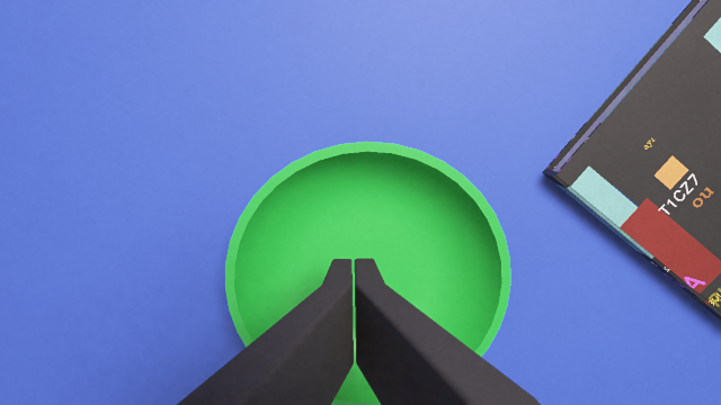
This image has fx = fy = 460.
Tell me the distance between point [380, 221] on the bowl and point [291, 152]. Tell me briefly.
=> Straight-line distance, point [380, 221] on the bowl to point [291, 152]: 4 cm.
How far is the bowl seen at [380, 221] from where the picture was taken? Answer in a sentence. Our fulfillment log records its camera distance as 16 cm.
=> The camera sees the bowl seen at [380, 221] at a depth of 16 cm.
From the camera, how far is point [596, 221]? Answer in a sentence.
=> Seen from the camera, point [596, 221] lies at a depth of 16.5 cm.
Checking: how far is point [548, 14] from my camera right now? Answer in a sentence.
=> Point [548, 14] is at a depth of 15 cm.
